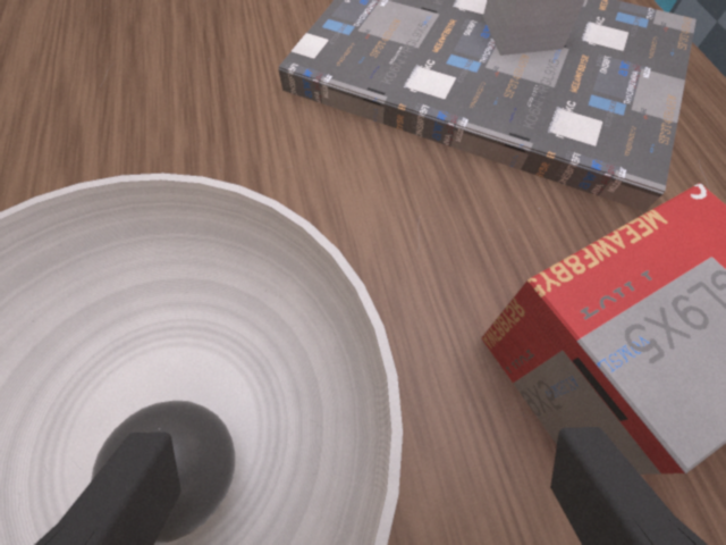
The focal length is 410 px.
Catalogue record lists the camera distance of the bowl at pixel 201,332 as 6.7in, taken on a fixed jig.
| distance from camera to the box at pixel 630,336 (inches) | 4.5 |
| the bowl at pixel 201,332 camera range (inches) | 6.7 |
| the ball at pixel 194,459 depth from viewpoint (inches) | 4.6 |
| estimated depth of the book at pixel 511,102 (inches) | 8.4 |
